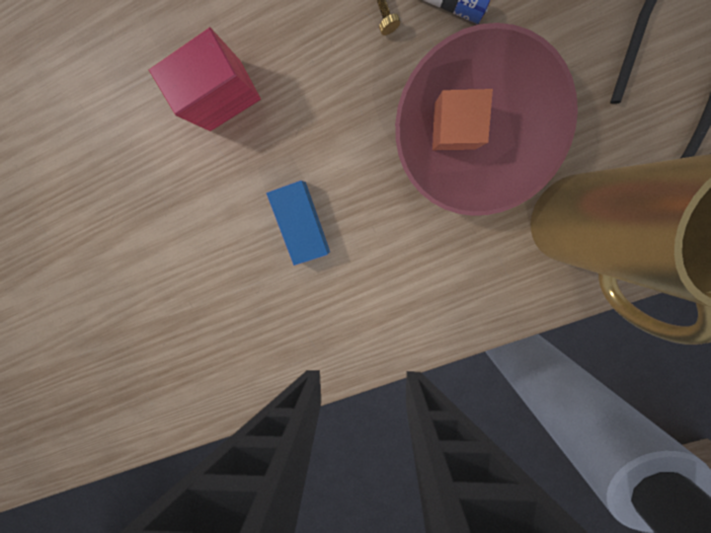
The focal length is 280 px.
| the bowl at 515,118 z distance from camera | 8 inches. |
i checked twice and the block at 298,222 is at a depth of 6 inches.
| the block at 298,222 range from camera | 6 inches. |
